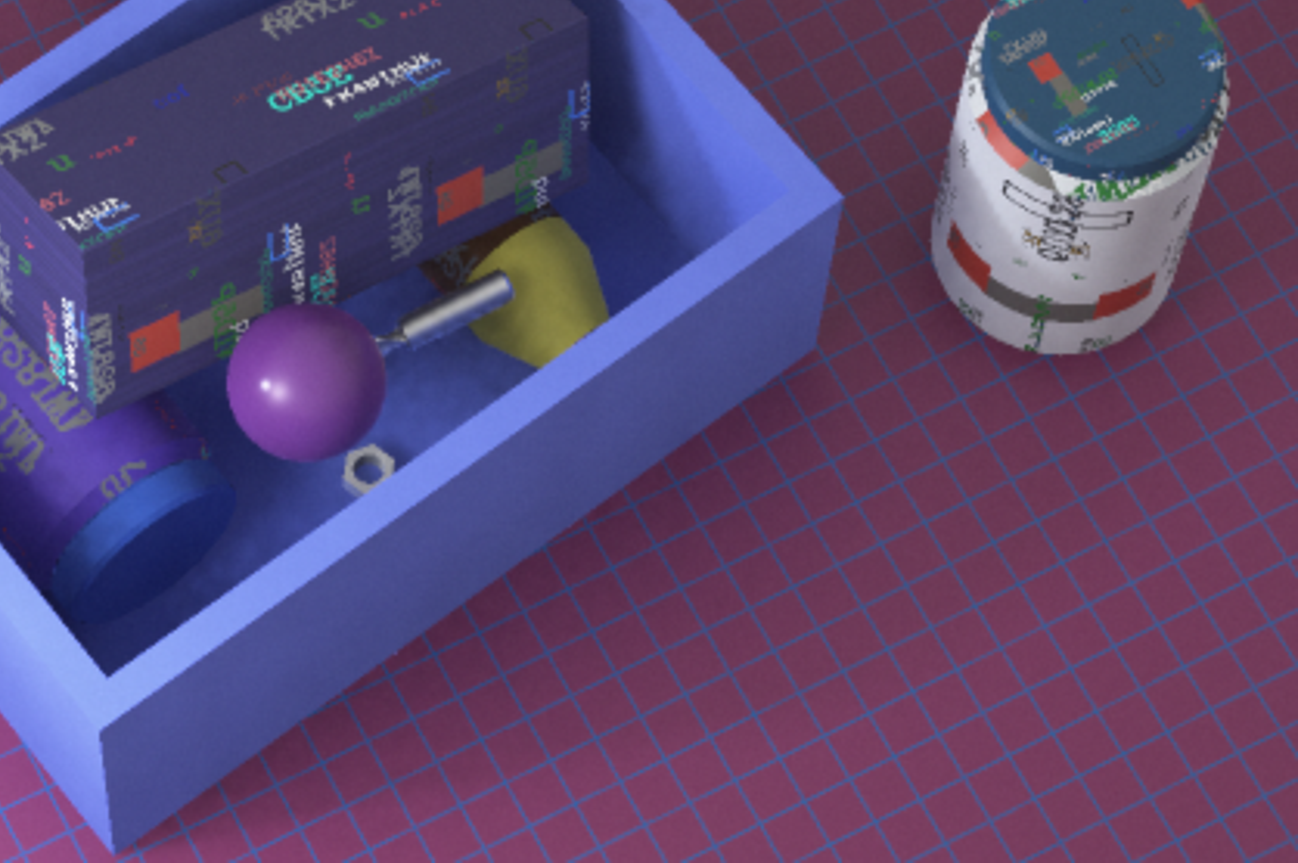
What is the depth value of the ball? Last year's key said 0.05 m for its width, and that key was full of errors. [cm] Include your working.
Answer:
Physical size ≈ 5.0 cm
Edge pixels: (251, 325), (361, 435)
Size in pixels = √((361 − 251)² + (435 − 325)²) = 156 px
Focal length ≈ 5380 px
Distance from the camera = focal length × physical size / size in pixels = 5380 × 5.0 / 156 = 172.4 cm
